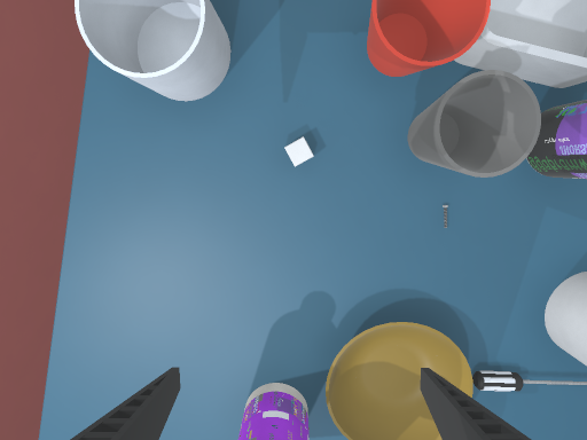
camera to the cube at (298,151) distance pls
33.2 centimeters
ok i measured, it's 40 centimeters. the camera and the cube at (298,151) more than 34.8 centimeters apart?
yes
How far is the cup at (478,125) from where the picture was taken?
37.5 centimeters
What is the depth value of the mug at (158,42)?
40.3 centimeters
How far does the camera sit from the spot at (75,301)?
45.5 centimeters
